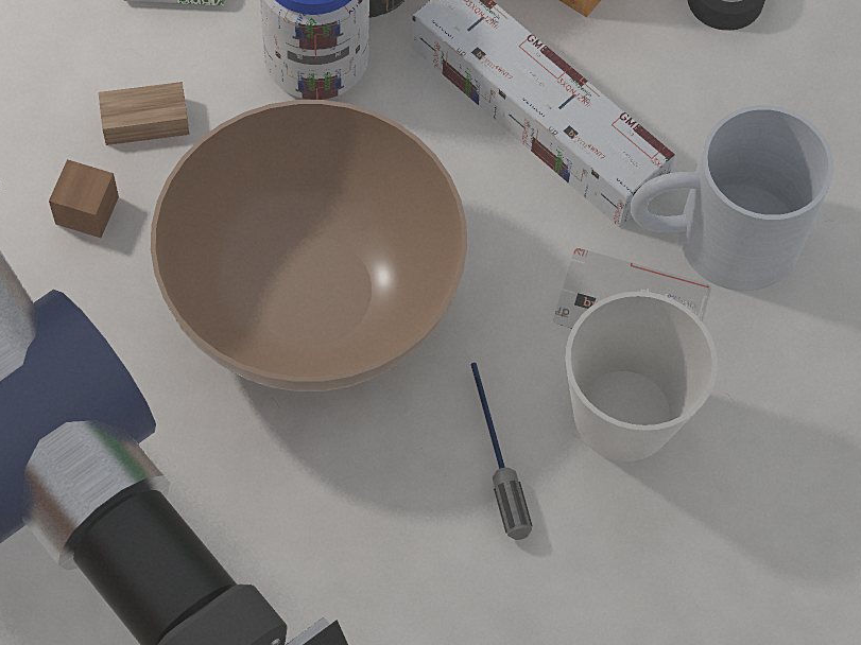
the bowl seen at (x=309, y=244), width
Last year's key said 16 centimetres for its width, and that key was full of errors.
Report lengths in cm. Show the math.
Depth ≈ 118.7 cm
Edges: (151, 245), (466, 245)
Apparent span = 466 − 151 = 315 px
Focal length ≈ 2040 px
Real span = depth × apparent span / focal length = 118.7 × 315 / 2040 = 18.3 cm
